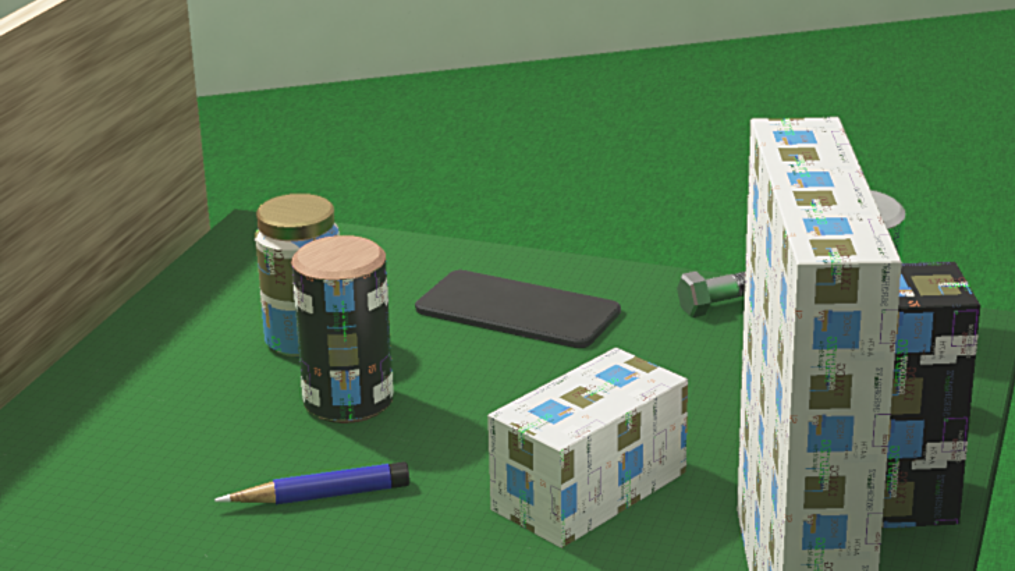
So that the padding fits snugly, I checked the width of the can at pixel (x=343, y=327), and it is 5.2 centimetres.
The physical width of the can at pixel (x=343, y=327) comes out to 5.2 centimetres.
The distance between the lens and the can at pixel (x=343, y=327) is 106.1 centimetres.
